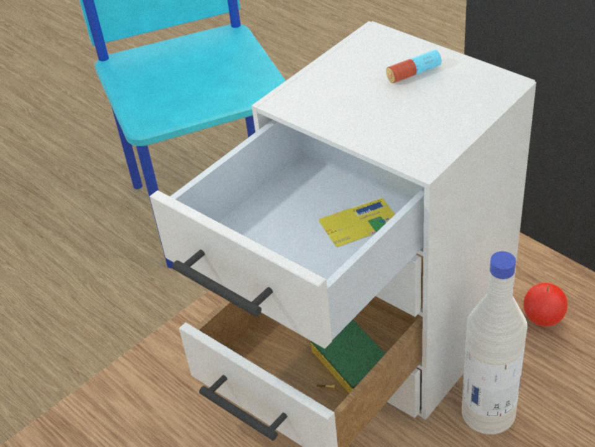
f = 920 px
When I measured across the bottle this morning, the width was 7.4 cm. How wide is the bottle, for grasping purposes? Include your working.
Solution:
Physical size ≈ 7.4 cm, as given
No estimate is needed, so the answer is 7.4 cm.
